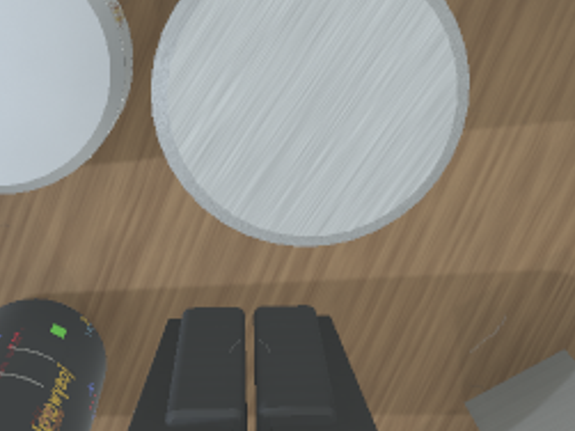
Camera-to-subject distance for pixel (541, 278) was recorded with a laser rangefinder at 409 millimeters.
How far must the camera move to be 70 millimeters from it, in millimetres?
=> That would be 339 millimeters.
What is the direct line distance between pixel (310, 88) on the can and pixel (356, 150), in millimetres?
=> I get 23 millimeters.
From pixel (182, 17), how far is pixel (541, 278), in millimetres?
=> 262 millimeters
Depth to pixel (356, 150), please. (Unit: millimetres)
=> 233 millimeters from the camera.
